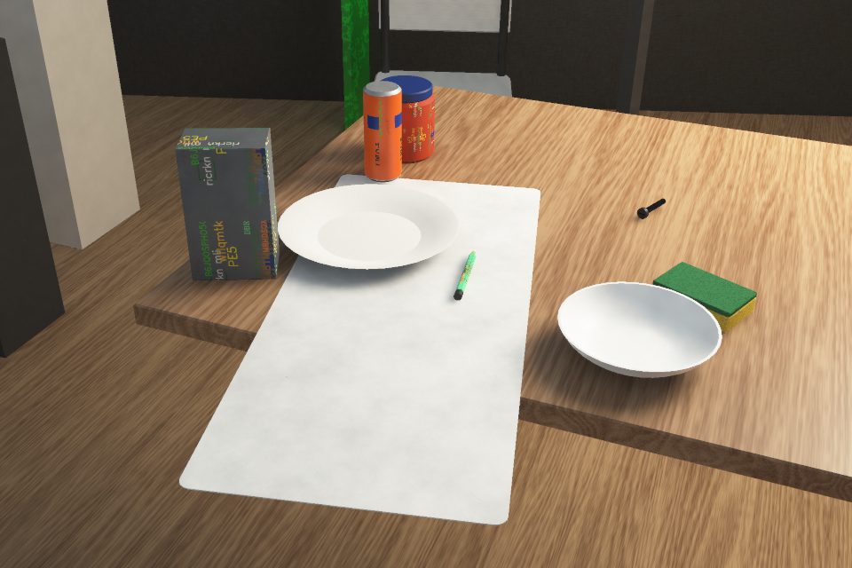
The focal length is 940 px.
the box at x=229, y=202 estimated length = 7 in
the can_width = 2 in
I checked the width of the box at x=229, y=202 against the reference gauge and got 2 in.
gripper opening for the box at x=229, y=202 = 2 in
